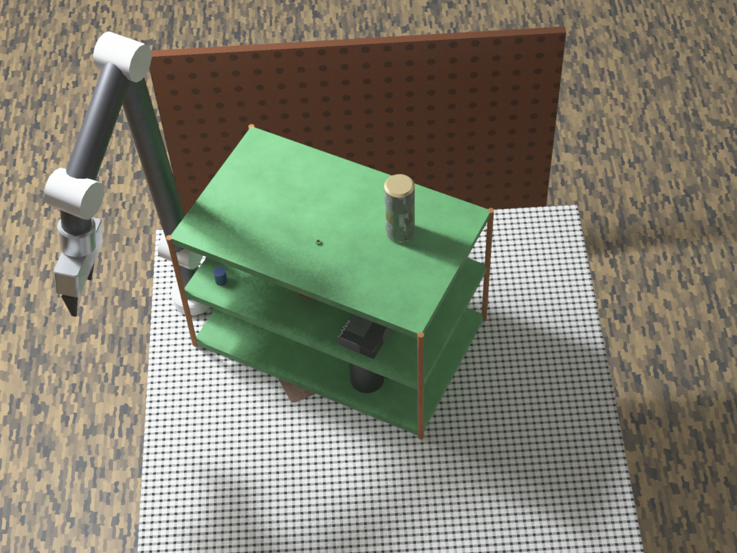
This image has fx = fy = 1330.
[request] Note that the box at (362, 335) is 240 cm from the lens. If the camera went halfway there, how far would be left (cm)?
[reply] 120 centimetres
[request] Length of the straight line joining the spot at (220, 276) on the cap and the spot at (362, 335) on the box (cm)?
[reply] about 30 centimetres
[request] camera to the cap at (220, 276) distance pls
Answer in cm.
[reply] about 249 centimetres
